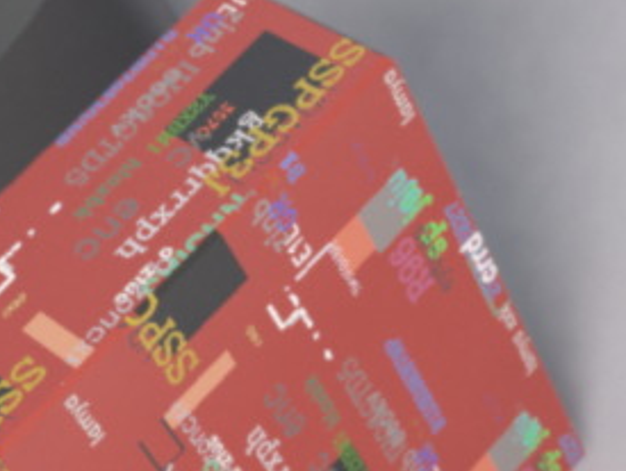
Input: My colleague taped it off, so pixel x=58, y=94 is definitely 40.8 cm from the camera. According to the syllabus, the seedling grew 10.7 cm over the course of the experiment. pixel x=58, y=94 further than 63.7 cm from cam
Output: no
